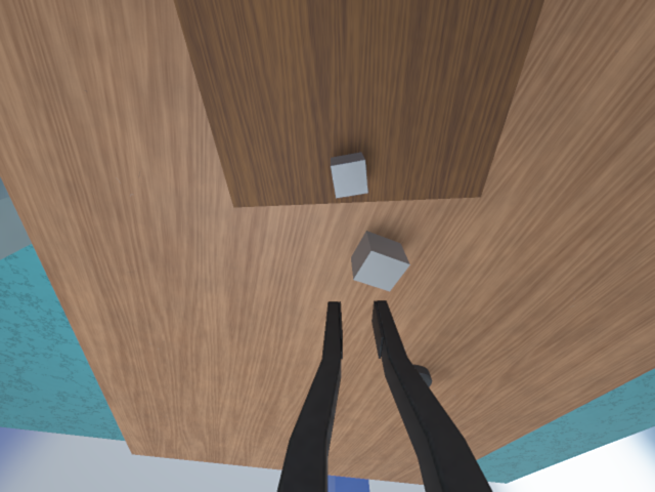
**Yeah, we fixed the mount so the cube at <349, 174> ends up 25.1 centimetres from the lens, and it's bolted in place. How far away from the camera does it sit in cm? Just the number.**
25.1

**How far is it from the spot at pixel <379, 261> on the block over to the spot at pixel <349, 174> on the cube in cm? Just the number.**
11.4

